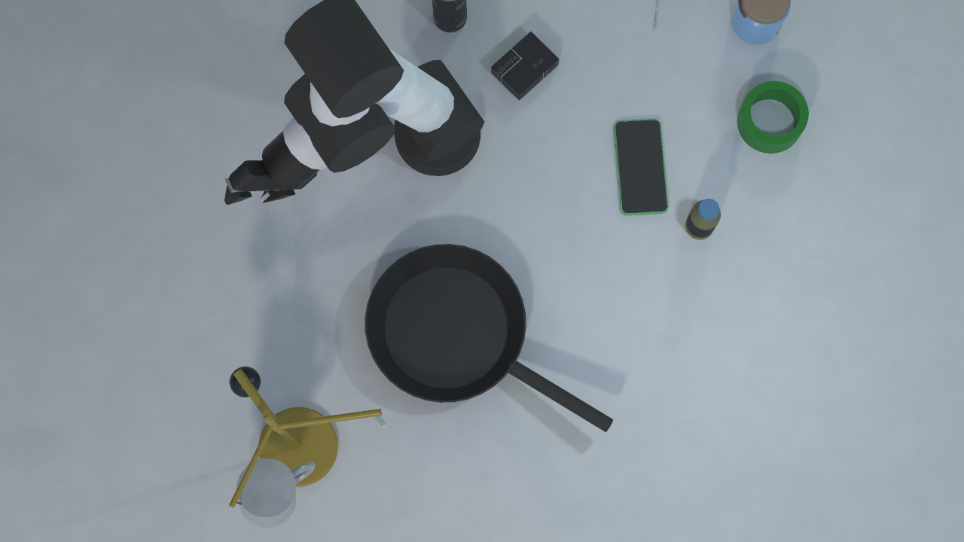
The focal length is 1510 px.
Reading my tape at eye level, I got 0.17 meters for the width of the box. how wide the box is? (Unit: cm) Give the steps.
True size ≈ 17.0 cm (your figure)
No estimate is needed, so the answer is 17.0 cm.
